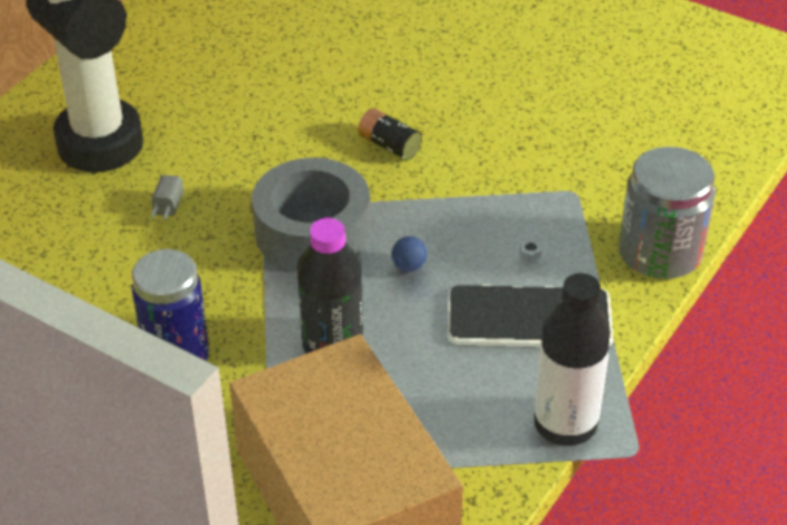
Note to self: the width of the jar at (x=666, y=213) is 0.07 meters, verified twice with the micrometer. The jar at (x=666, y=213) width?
0.07 meters
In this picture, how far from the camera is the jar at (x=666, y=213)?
1.28 meters
